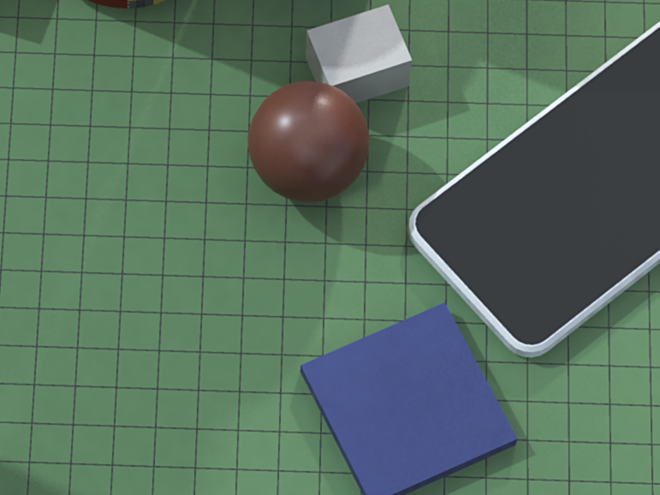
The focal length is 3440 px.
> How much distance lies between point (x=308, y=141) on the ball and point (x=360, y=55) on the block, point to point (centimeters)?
5.1 centimetres.
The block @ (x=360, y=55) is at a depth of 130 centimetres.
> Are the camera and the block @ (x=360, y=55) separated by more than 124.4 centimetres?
Yes.
